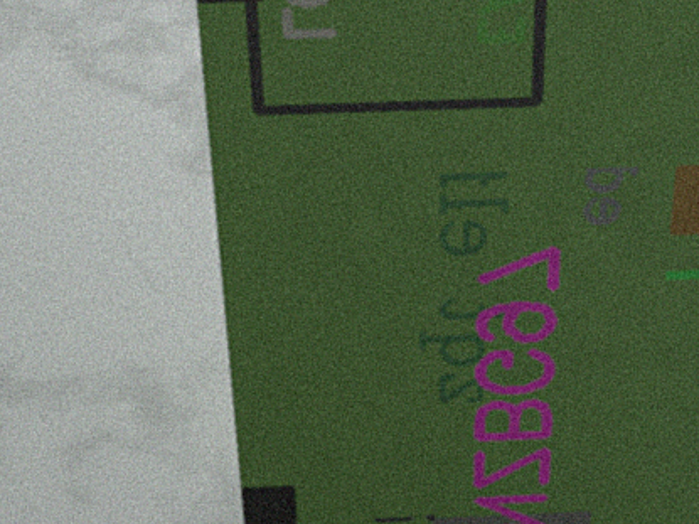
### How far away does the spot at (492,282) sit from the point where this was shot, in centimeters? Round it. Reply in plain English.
The camera sees the spot at (492,282) at a depth of 26 centimeters.

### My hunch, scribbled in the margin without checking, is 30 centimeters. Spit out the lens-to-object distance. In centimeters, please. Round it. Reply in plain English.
The spot at (492,282) is at a depth of 26 centimeters.

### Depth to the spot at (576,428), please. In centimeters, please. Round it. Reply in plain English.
The range from the camera to the spot at (576,428) is 27 centimeters.

